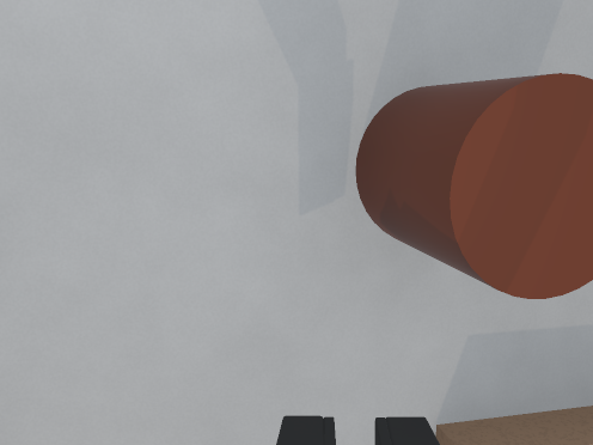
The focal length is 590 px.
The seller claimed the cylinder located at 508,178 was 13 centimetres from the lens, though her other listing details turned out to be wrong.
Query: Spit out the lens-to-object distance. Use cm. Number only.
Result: 12.2
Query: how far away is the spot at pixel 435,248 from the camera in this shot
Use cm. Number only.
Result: 13.7
